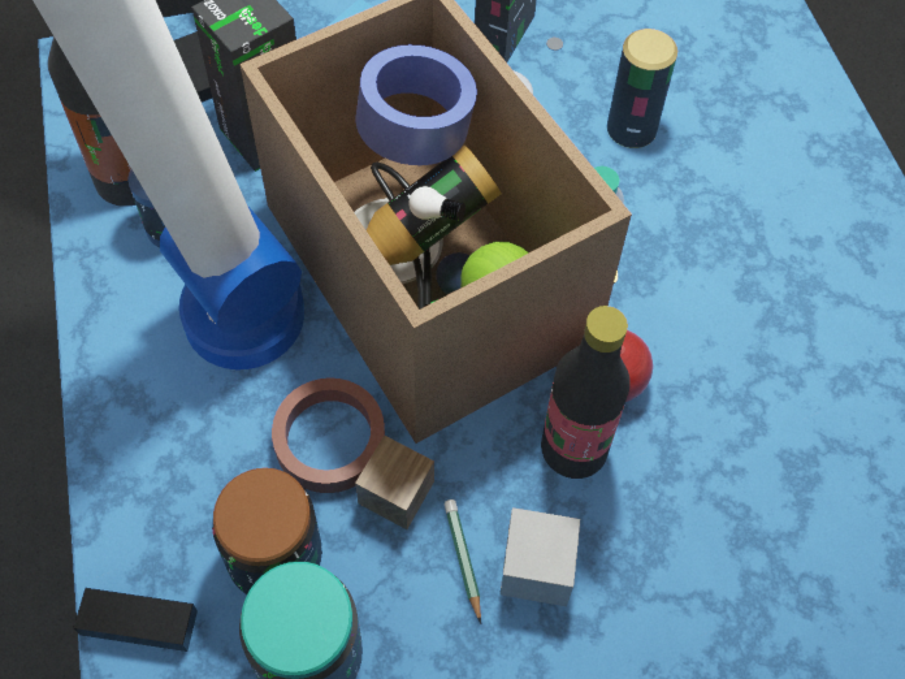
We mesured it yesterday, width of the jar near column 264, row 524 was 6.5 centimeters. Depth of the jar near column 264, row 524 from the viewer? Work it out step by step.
True size = 6.5 cm (as stated)
Edges: (216, 544), (312, 506)
Size in the image = sqrt((312 - 216)^2 + (544 - 506)^2) = 103 px
Focal length: about 1190 px
Distance = focal length * true size / size in the image = 1190 * 6.5 / 103 = 75.1 cm
